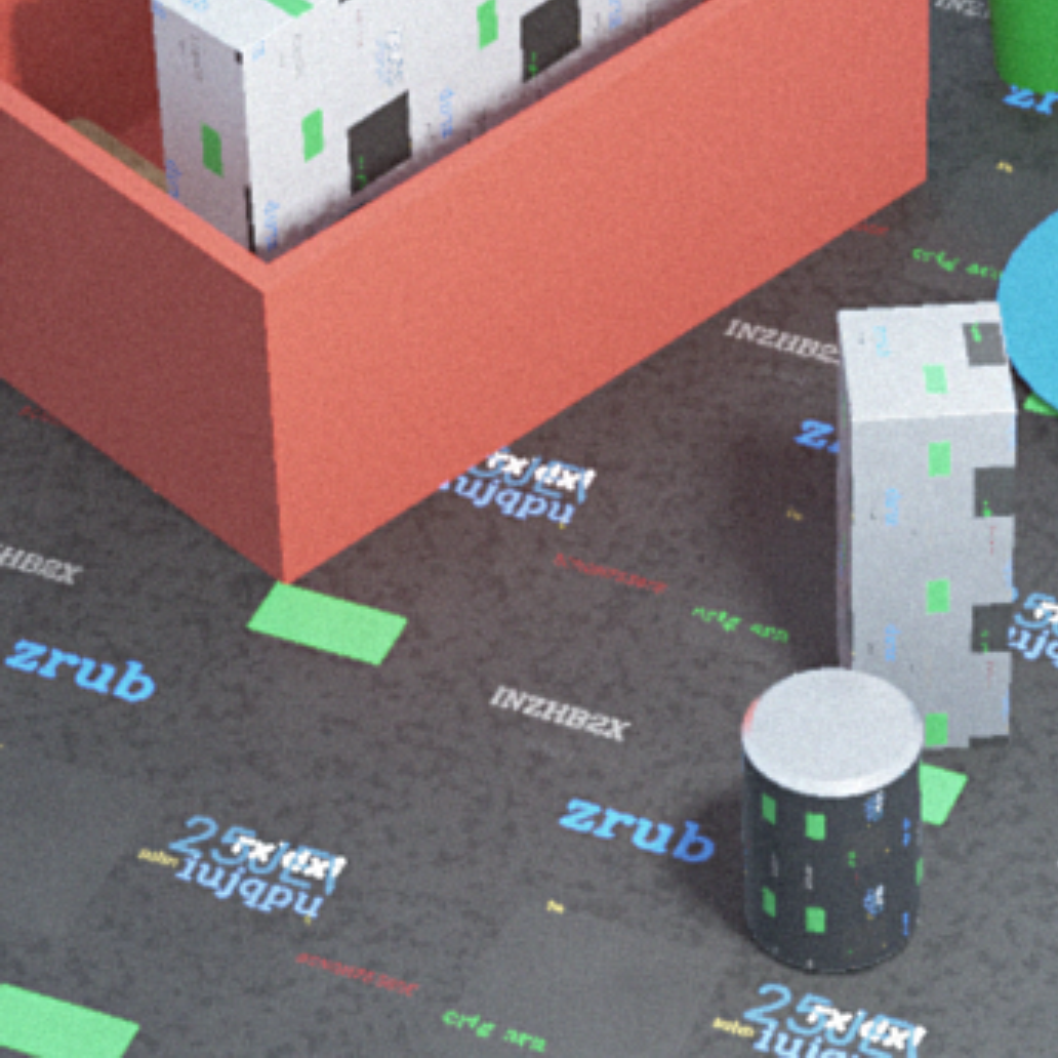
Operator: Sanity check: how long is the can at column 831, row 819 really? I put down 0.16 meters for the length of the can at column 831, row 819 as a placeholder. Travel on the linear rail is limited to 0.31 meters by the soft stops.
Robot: Approx. 0.12 meters.
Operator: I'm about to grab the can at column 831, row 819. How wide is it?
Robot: Approx. 0.07 meters.
